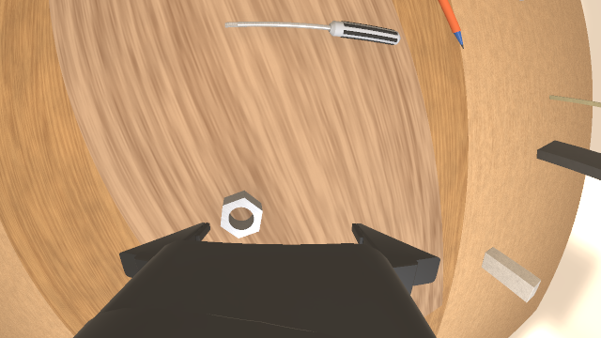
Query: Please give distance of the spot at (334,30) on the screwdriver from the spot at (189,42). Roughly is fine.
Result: 11 centimeters
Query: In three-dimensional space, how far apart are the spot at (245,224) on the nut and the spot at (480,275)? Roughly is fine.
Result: 218 centimeters
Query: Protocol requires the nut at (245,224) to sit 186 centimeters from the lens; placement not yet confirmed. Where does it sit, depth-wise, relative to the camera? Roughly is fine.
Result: 20 centimeters
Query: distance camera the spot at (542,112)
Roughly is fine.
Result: 126 centimeters
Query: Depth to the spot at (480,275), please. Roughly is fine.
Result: 153 centimeters
